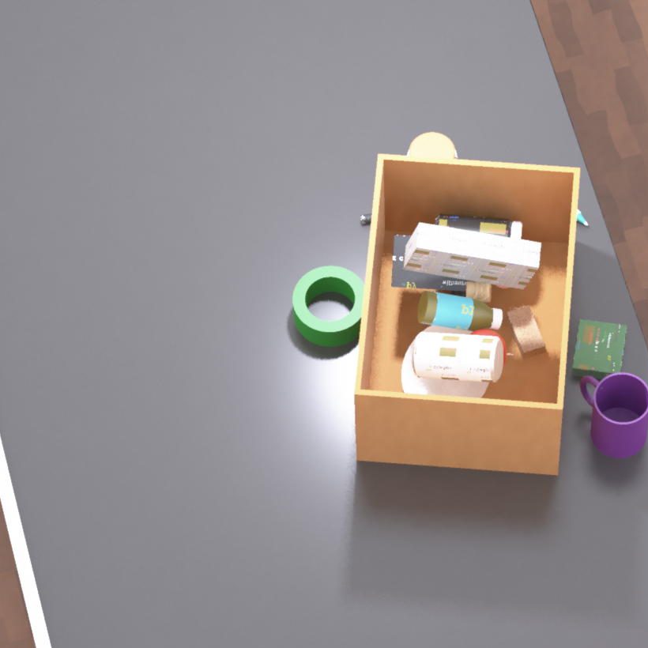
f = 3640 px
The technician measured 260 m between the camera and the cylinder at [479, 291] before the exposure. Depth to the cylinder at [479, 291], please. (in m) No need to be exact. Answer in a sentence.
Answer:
It looks closer to 5.4 m, so I'd double-check that 260 m.
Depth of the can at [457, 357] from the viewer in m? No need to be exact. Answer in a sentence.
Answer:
The depth is 5.2 m.
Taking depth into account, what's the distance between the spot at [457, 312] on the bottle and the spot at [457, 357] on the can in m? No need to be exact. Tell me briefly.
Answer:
Roughly 0.1 m in a straight line.
